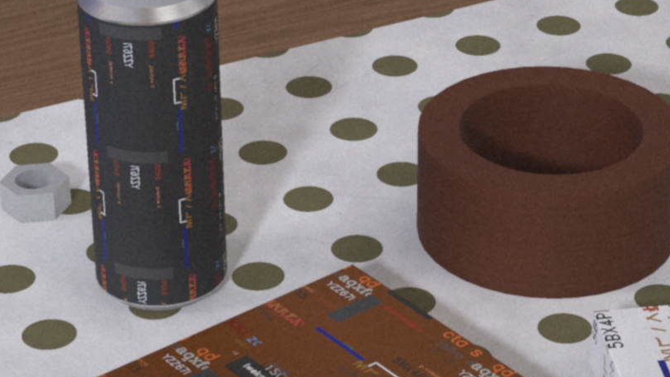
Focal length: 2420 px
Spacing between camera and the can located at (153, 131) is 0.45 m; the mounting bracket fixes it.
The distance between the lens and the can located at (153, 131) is 0.45 m.
